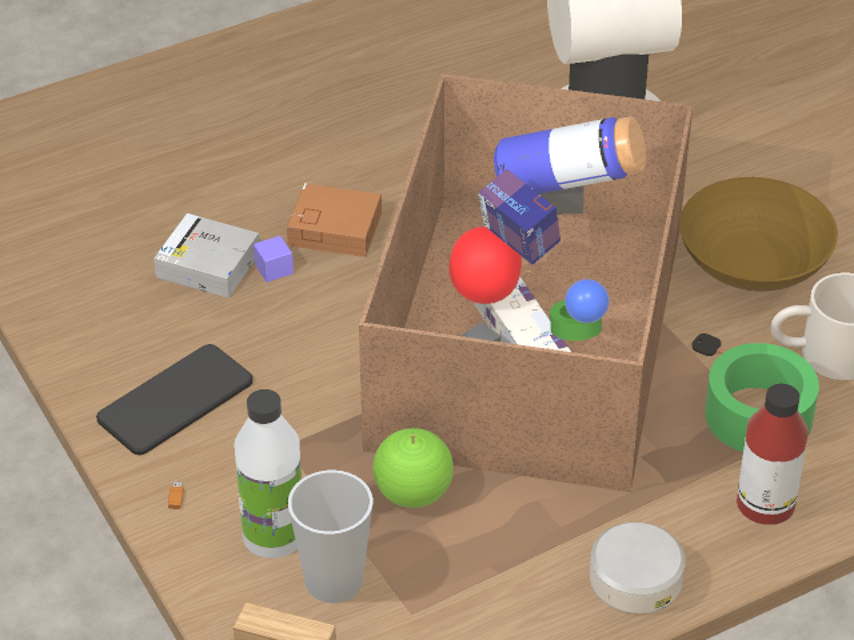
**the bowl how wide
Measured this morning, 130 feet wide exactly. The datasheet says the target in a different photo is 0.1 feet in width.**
I think there's been a mix-up: it looks like 0.5 feet, not 130 feet.

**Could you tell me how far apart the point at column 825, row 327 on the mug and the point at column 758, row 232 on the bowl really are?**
0.7 feet

